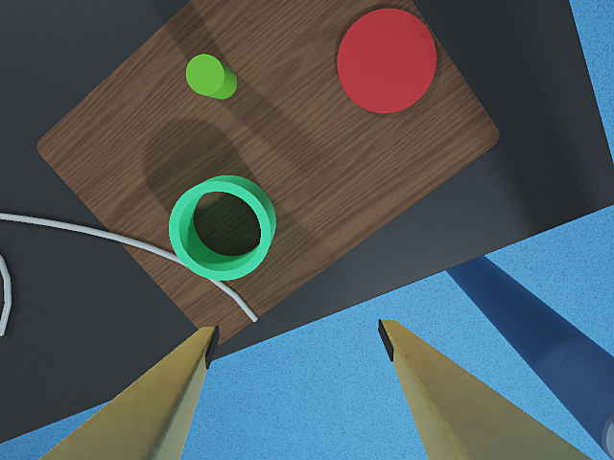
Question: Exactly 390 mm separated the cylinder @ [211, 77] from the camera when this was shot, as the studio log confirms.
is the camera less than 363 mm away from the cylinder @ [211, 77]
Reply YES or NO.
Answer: NO

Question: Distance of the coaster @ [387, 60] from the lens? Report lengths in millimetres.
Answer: 438 mm

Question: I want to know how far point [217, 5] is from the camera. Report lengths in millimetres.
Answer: 434 mm

